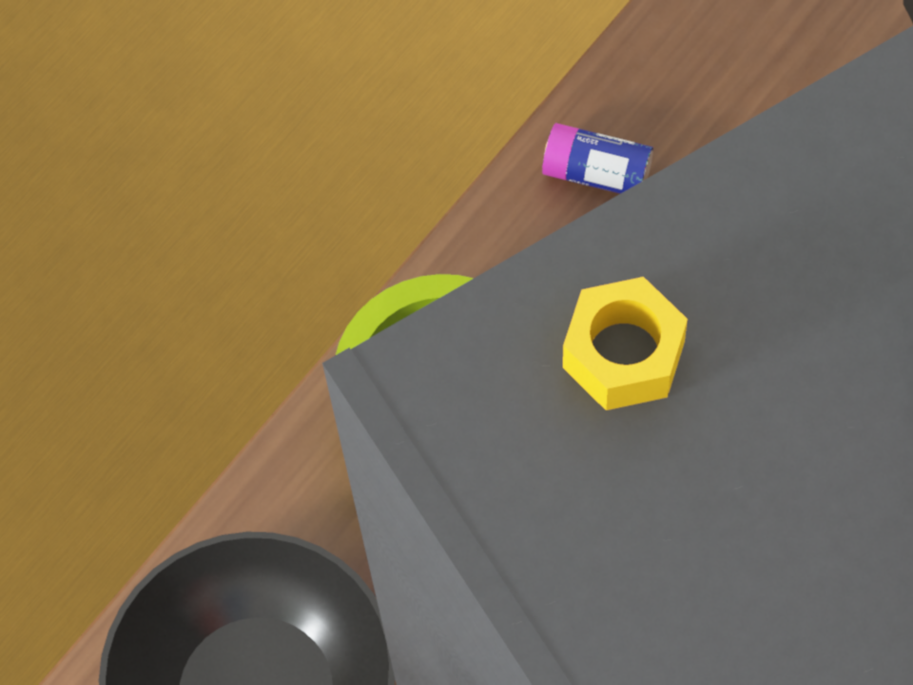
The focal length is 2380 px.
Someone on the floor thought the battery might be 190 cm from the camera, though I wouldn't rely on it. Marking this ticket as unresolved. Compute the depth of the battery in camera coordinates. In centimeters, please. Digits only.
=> 116
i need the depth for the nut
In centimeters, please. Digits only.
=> 70
